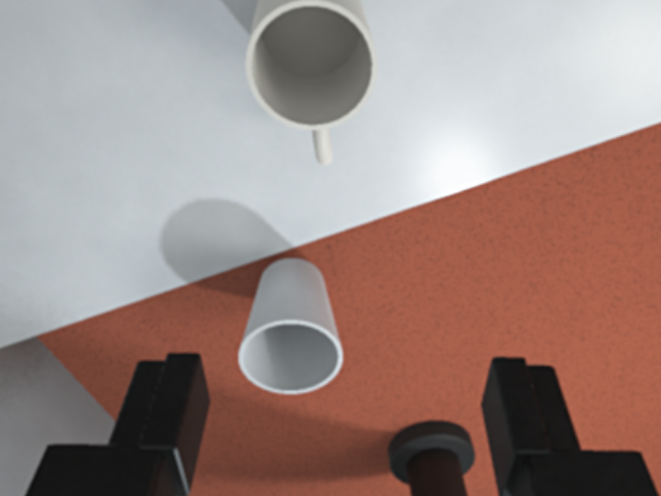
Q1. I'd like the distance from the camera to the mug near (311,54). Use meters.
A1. 0.393 m from the camera.

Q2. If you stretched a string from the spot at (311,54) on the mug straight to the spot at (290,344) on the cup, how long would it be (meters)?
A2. Straight line: 0.221 m.

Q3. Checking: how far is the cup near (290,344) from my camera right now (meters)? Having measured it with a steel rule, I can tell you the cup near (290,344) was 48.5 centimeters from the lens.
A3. It's 0.485 m, as stated.

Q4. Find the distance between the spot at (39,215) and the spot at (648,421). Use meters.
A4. 0.613 m

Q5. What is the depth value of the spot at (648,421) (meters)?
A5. That's 0.633 m.

